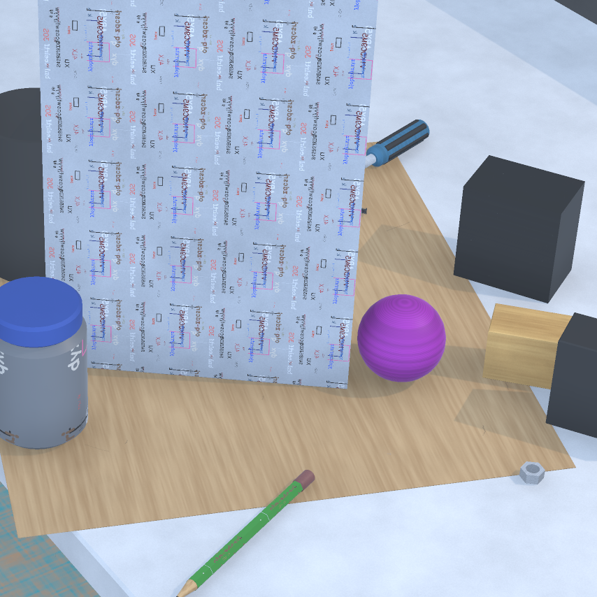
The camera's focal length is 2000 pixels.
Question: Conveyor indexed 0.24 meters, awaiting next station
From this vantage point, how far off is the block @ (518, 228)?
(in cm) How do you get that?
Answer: Real span ≈ 8.3 cm
Opposite edges: (460, 213), (574, 244)
Span in the image = √((574 − 460)² + (244 − 213)²) = 118 px
Depth = focal length × real span / span in the image = 2000 × 8.3 / 118 = 140.7 cm
